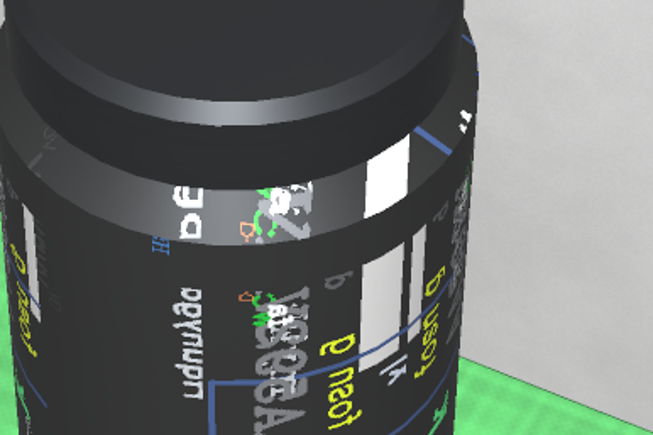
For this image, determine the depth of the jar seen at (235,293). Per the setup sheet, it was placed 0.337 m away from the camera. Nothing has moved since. 0.337 m
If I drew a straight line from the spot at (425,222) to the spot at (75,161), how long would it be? 0.038 m
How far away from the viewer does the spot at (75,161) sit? 0.336 m
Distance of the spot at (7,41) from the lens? 0.341 m
